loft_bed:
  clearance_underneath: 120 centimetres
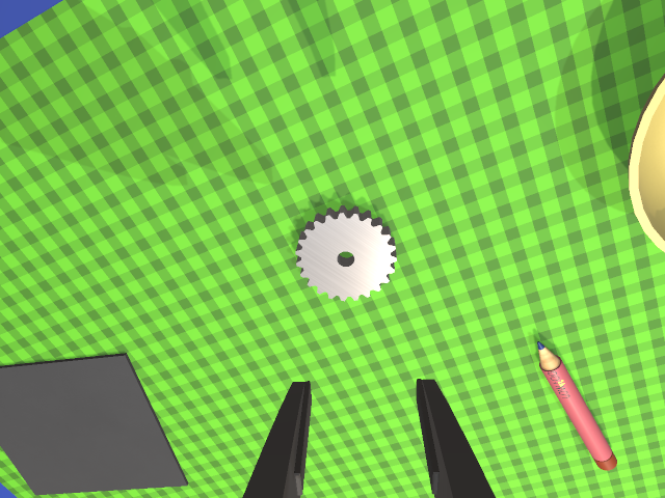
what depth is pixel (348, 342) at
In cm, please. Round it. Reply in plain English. Roughly 24 centimetres.
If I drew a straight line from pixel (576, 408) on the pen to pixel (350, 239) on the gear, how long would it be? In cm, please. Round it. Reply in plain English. Approximately 14 centimetres.
